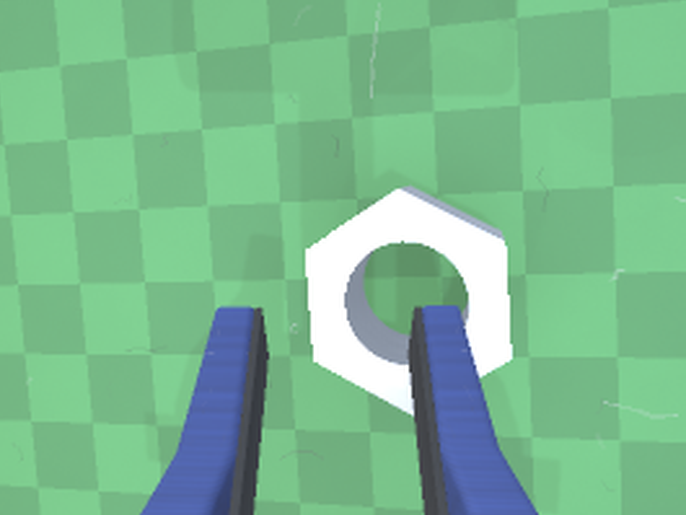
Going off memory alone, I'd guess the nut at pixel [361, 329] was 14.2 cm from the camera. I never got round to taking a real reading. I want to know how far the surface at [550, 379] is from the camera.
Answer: ~13.2 cm
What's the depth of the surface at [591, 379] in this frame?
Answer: ~13.1 cm
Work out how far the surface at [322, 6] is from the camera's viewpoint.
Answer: ~13.1 cm
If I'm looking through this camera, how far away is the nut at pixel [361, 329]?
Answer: ~12.5 cm
